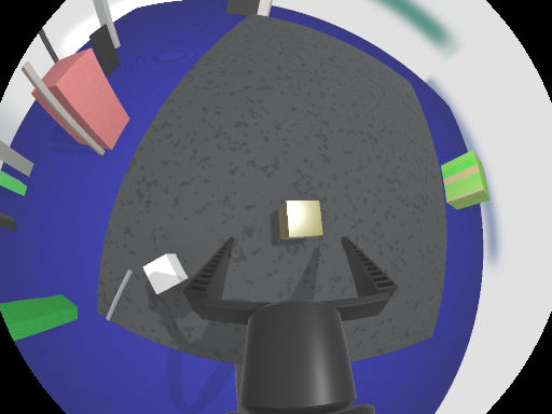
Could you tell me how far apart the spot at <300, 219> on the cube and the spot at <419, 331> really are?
About 33.8 cm

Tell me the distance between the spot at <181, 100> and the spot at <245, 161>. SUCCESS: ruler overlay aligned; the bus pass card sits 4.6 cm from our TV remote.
About 14.4 cm

